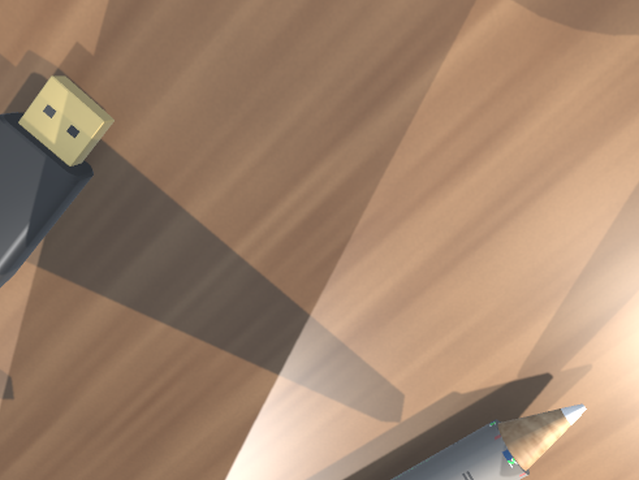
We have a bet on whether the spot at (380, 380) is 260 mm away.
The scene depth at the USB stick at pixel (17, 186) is 106 mm.
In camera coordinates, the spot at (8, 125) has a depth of 102 mm.
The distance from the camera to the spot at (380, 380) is 122 mm.
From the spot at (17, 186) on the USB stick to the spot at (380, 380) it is 86 mm.
